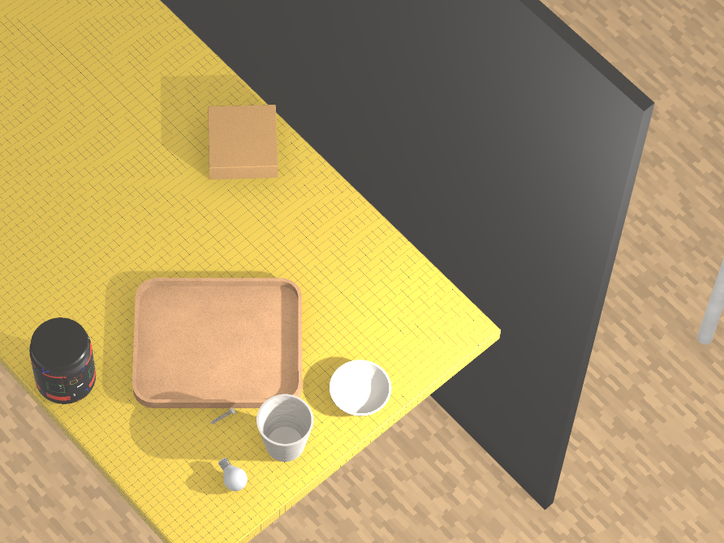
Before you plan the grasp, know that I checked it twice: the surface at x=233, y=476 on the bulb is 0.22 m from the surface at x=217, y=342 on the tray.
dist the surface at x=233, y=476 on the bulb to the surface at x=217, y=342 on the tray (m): 0.22
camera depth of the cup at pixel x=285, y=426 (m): 3.25
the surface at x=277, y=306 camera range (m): 3.34
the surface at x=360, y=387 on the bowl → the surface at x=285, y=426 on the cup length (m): 0.12
